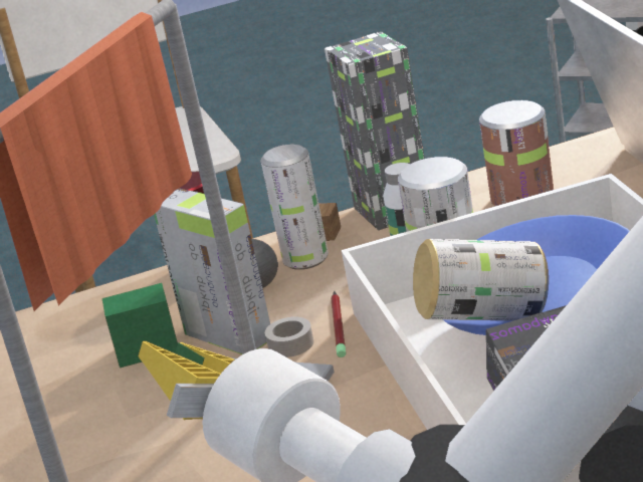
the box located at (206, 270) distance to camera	55.9 in
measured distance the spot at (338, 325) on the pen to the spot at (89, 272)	15.6 in
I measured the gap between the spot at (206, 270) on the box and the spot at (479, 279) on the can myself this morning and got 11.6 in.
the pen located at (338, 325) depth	56.6 in
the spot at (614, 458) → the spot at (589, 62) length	31.1 in
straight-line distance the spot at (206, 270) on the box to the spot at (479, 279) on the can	11.6 in
